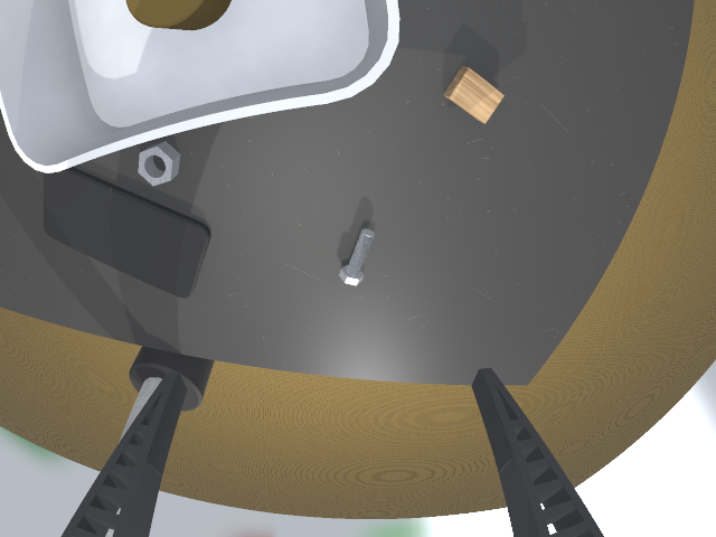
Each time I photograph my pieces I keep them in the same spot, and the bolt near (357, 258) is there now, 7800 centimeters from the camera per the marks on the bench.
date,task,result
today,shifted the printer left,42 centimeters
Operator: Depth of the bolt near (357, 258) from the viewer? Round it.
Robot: Roughly 25 centimeters. The 7800 centimeters figure must have the wrong number or unit.
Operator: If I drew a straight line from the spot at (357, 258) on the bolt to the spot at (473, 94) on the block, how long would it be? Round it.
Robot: 14 centimeters
